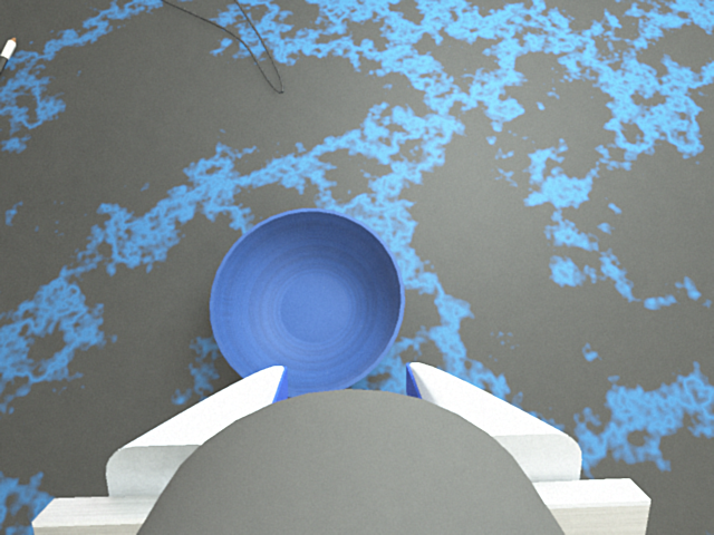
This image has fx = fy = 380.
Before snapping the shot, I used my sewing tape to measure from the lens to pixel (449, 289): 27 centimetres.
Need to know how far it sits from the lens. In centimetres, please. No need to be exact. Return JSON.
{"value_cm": 27}
